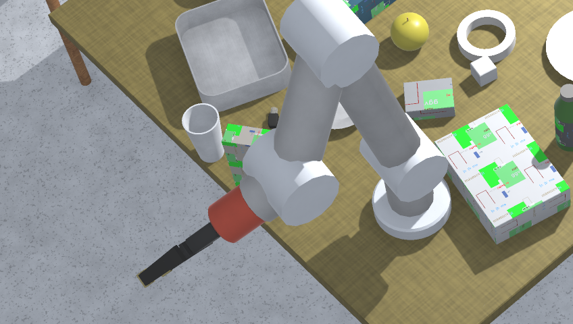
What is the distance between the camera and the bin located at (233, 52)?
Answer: Around 3.51 m.
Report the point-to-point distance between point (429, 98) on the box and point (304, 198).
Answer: Around 0.63 m.
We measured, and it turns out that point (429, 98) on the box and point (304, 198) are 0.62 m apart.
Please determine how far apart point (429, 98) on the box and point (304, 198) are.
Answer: 0.62 m.
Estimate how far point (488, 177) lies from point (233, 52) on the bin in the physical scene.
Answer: Around 0.59 m.
